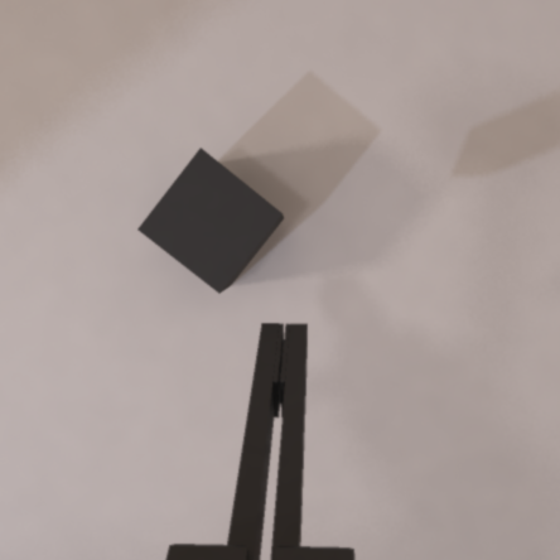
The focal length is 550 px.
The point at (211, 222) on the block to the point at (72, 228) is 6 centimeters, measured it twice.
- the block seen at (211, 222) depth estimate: 16 centimeters
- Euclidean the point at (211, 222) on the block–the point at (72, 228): 6 centimeters
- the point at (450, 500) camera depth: 20 centimeters
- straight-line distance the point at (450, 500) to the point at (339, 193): 12 centimeters
